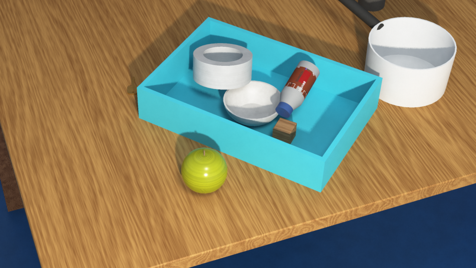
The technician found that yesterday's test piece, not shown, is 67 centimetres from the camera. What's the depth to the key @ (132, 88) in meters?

1.68 m.

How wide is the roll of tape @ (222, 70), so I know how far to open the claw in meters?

0.11 m.

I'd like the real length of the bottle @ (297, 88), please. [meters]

0.12 m.

